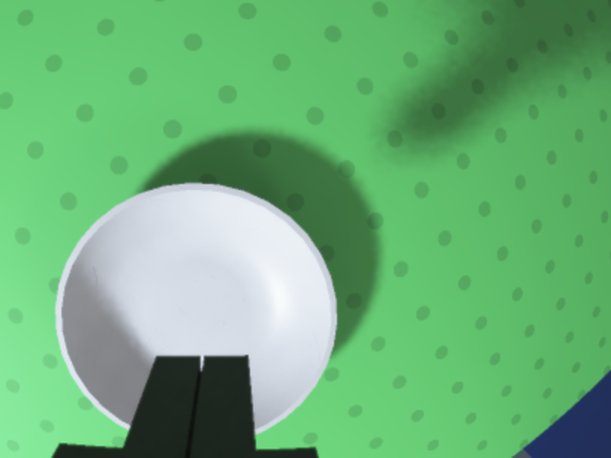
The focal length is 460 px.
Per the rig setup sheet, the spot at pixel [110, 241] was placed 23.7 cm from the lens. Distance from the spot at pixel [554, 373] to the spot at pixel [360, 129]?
It comes to 28.1 cm.
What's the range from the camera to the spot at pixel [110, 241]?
Depth: 23.7 cm.
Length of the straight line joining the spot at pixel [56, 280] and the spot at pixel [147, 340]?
I get 7 cm.
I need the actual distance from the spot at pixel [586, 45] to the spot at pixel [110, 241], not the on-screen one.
It comes to 39.1 cm.
